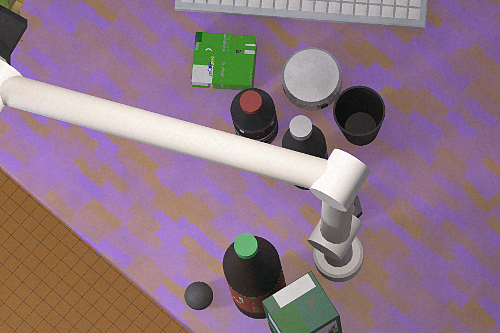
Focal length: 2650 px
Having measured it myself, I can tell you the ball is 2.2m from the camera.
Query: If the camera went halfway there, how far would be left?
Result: 1.1m
